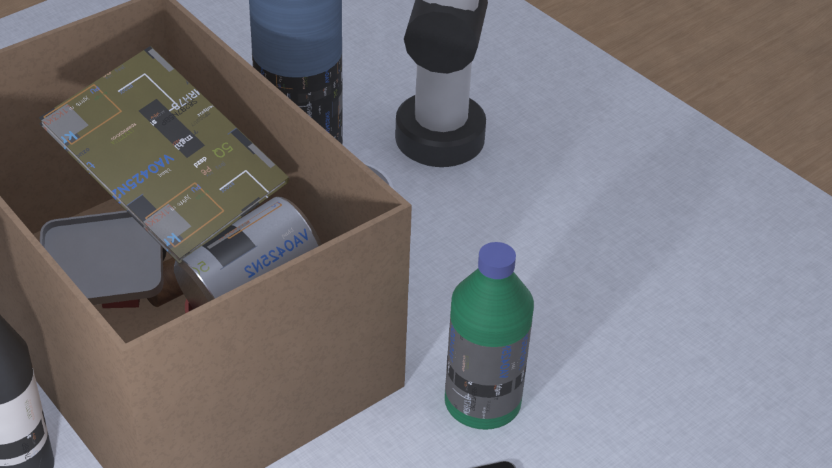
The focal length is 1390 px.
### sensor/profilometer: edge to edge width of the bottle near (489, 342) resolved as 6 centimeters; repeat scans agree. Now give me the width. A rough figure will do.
6 centimeters.

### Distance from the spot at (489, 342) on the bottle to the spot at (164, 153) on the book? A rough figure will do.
29 centimeters.

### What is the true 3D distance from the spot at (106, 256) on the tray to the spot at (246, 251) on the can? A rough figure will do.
19 centimeters.

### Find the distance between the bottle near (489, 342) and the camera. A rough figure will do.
102 centimeters.

